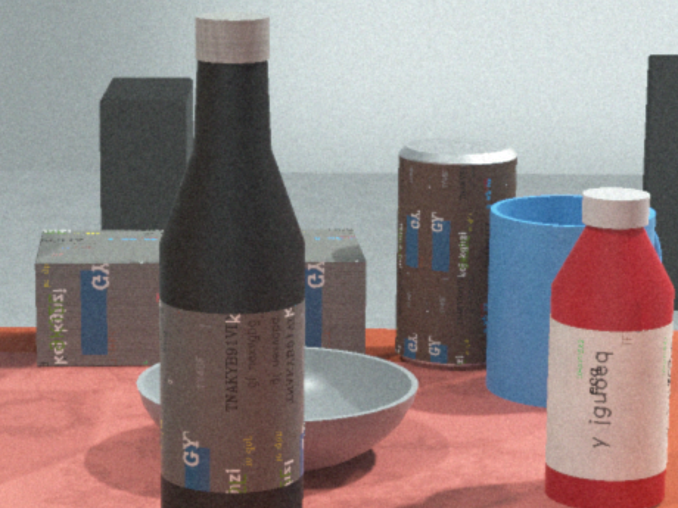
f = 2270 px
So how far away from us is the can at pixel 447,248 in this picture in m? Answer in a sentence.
Relative to the camera, the can at pixel 447,248 sits at a depth of 1.243 metres.
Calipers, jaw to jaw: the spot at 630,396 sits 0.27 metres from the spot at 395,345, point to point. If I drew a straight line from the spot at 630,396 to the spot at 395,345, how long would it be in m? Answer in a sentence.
Between the spot at 630,396 and the spot at 395,345, the distance is 0.27 metres.
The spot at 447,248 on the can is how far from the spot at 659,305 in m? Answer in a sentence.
In the real scene, the spot at 447,248 on the can and the spot at 659,305 are separated by 0.231 metres, point to point.
